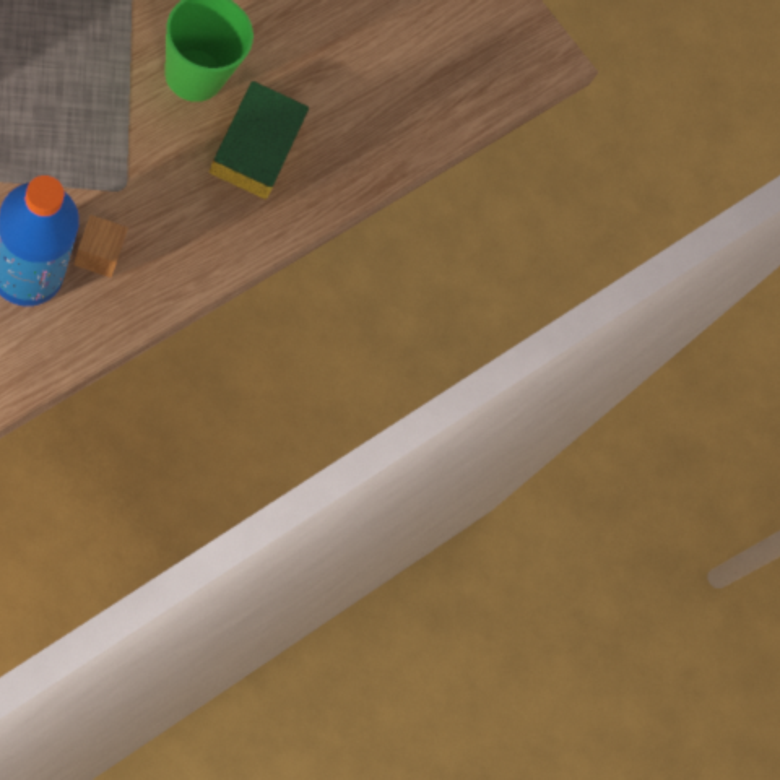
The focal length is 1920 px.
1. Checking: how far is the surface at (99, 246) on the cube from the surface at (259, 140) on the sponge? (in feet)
approx. 0.6 ft
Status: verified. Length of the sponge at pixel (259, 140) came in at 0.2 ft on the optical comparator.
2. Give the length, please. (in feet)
0.2 ft
